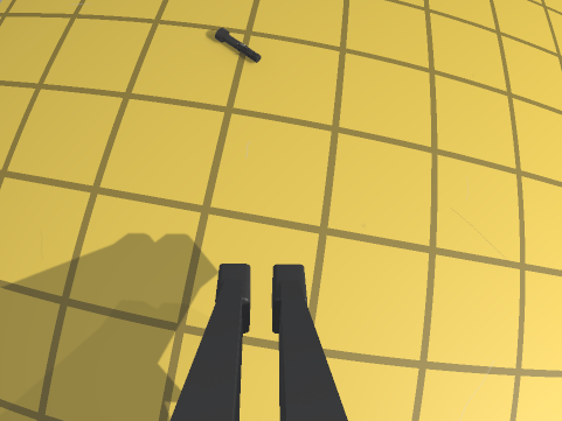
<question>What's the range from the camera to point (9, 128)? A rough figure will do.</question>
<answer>0.21 metres.</answer>
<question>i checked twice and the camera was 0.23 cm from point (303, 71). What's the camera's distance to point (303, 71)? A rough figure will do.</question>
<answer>Roughly 0.23 metres. The 0.23 cm figure must have the wrong number or unit.</answer>
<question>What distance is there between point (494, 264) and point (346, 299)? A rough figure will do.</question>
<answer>0.08 metres.</answer>
